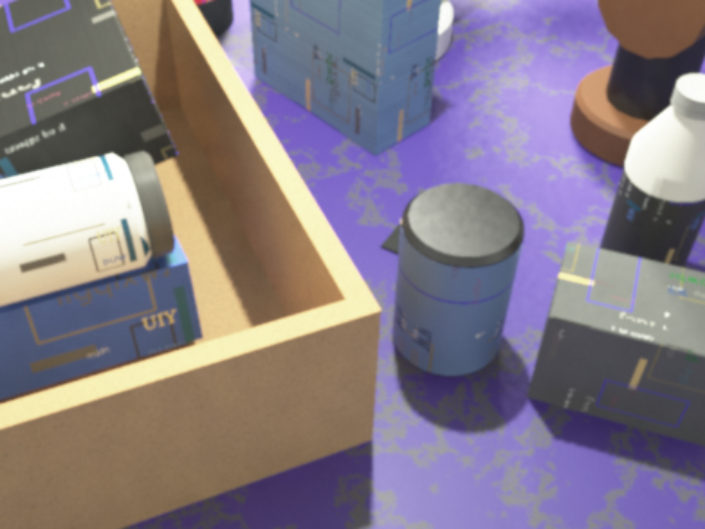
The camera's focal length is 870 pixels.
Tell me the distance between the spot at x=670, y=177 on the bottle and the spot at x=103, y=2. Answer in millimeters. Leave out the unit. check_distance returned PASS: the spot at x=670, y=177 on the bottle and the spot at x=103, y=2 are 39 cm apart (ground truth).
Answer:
390
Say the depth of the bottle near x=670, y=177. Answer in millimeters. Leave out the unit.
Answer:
554
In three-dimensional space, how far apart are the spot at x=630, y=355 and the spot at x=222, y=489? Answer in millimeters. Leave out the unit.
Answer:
253
